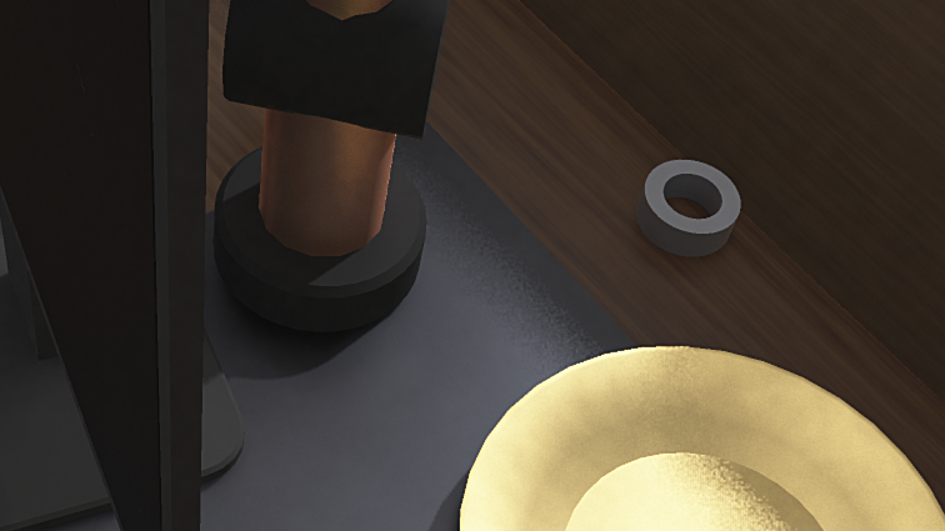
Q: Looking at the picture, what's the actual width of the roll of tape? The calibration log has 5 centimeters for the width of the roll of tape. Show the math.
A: Real span = 5.0 cm (your figure)
No estimate is needed, so the answer is 5.0 cm.
